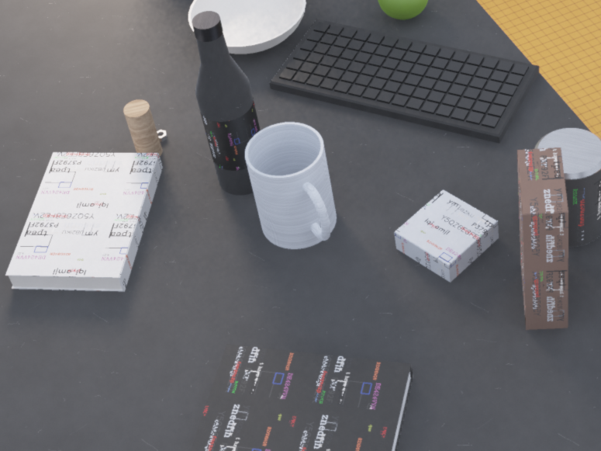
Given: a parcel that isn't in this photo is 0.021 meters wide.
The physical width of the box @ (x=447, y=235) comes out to 0.08 meters.
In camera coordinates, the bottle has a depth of 1.41 meters.
